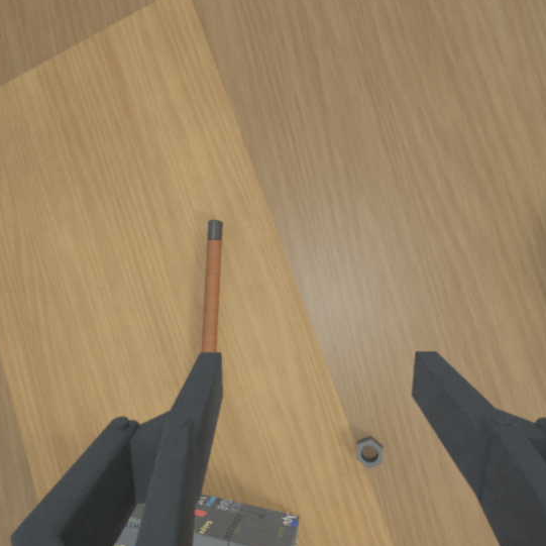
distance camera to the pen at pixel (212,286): 290 millimeters
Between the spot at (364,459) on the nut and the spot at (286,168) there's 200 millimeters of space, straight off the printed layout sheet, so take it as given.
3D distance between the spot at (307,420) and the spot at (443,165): 190 millimeters
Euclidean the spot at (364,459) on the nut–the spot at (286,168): 200 millimeters
